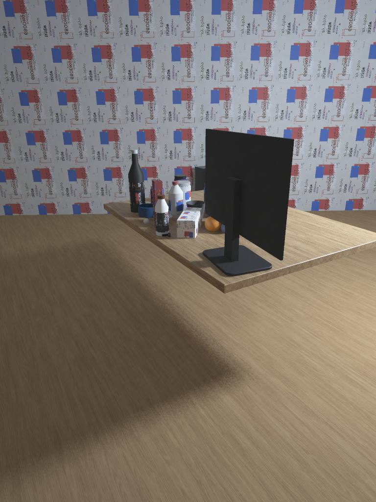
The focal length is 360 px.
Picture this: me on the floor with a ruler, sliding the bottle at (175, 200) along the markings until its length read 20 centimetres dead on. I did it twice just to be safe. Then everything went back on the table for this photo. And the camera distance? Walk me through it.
Real size ≈ 20.0 cm (as stated)
Edge pixels: (175, 181), (175, 217)
Size in the image = 217 - 181 = 36 px
Depth = focal length · real size / size in the image = 360 · 20.0 / 36 = 200.0 cm
